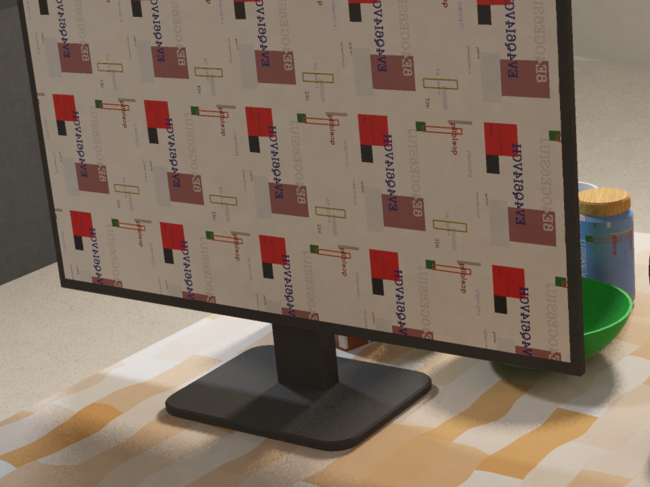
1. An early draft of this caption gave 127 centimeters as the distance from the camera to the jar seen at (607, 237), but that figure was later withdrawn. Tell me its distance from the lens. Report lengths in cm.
Around 153 centimeters.
